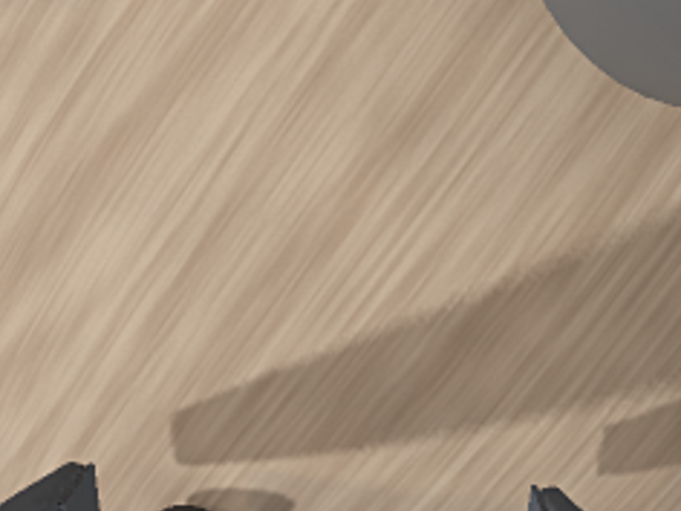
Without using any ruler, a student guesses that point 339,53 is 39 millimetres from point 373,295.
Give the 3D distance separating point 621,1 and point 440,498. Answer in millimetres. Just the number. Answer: 100
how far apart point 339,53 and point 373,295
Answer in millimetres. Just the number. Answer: 44
